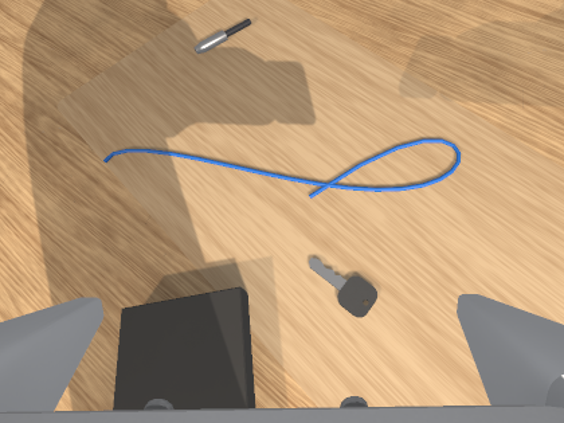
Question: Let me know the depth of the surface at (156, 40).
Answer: 41.3 cm.

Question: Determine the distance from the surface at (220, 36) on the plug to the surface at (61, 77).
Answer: 16.4 cm.

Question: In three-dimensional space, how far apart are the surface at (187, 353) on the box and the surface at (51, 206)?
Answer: 18.1 cm.

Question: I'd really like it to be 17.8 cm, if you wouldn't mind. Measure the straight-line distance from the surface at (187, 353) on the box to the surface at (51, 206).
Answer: 18.1 cm.

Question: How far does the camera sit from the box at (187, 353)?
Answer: 26 cm.

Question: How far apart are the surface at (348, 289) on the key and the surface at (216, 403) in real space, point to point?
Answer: 10.3 cm.

